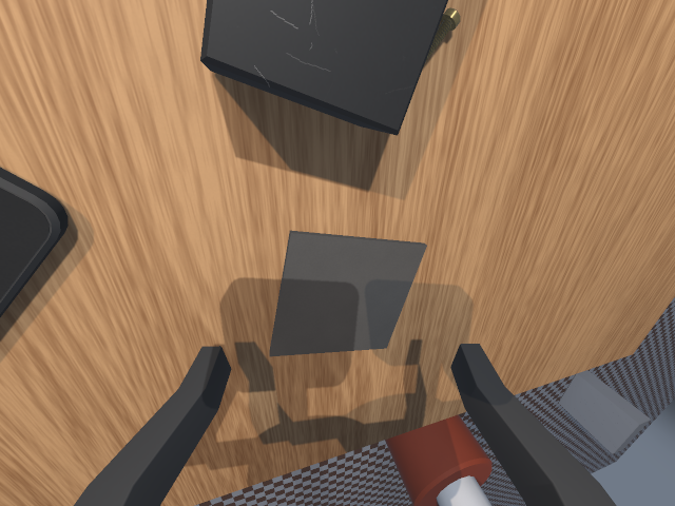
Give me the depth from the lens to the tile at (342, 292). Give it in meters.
Approximately 0.14 m.

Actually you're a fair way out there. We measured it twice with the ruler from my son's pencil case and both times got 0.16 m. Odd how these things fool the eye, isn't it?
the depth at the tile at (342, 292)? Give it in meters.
0.16 m.

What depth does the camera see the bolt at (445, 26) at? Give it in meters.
Approximately 0.11 m.

